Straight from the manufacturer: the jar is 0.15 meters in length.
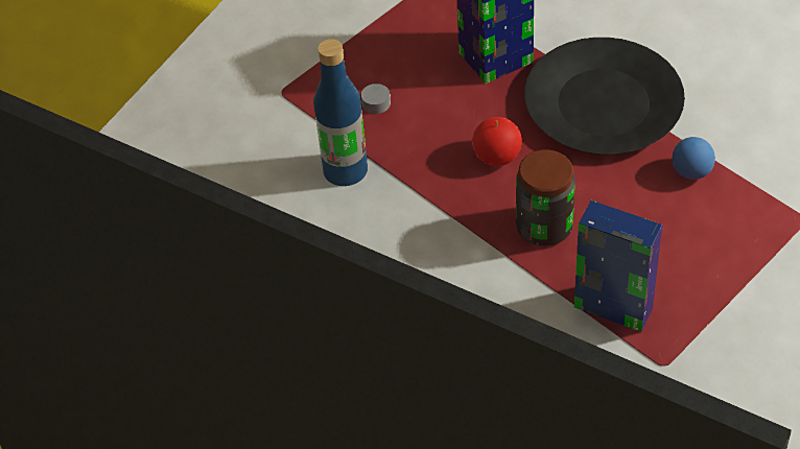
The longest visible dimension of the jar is 0.15 meters.
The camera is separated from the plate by 2.56 meters.
